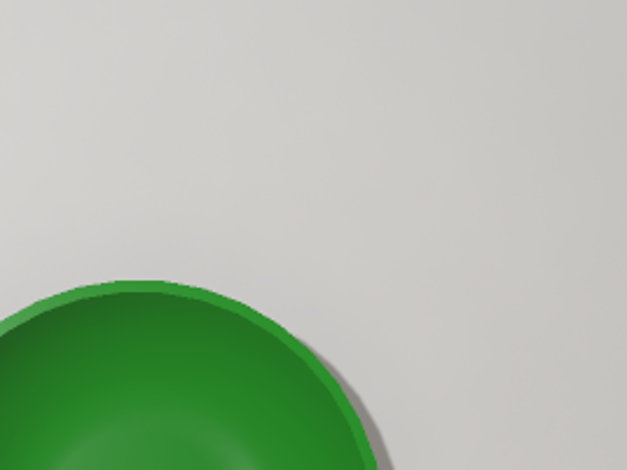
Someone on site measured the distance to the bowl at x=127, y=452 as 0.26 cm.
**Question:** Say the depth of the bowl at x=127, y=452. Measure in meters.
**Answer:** About 0.255 m, going by the photo. Is 0.26 cm a typo?

